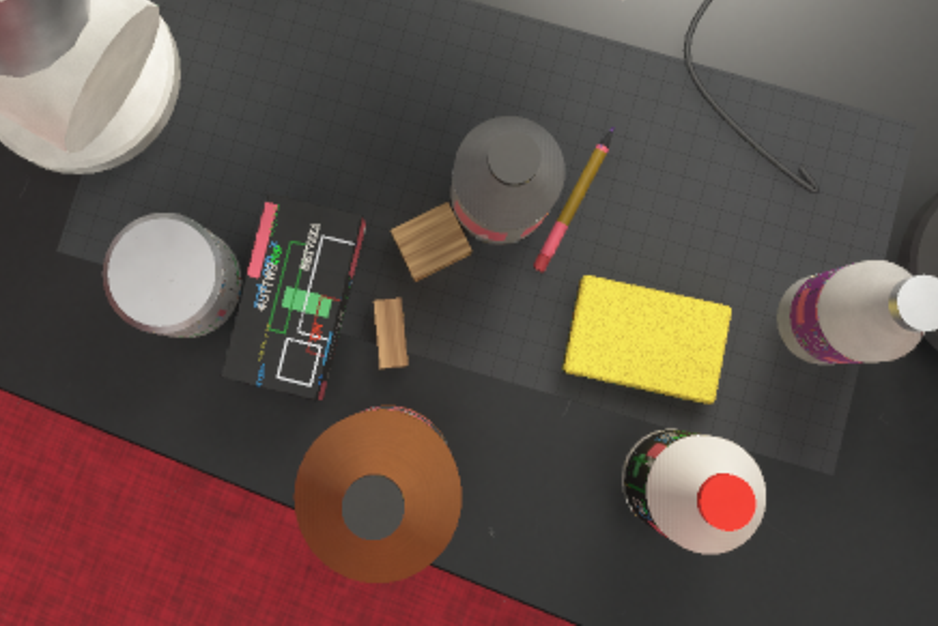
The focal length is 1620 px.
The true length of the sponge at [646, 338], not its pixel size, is 10.2 centimetres.
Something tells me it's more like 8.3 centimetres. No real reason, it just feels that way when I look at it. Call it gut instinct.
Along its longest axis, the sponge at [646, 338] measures 10.2 centimetres.
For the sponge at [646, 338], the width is 6.5 centimetres.
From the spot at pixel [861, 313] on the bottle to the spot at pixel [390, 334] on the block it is 31 centimetres.
